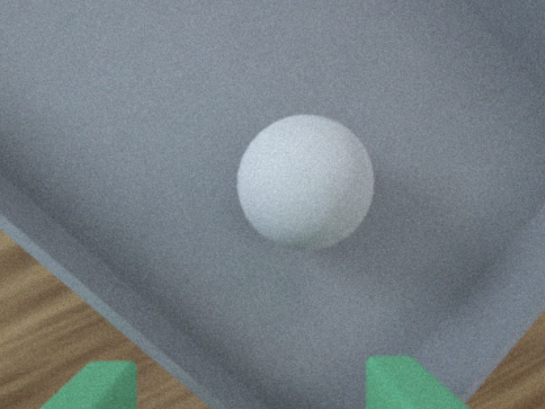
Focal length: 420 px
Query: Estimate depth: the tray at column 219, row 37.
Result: 149 millimetres.
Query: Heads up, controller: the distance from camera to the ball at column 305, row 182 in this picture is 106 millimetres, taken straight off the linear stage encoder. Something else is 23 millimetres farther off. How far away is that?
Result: 129 millimetres.
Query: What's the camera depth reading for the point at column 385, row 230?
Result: 153 millimetres.
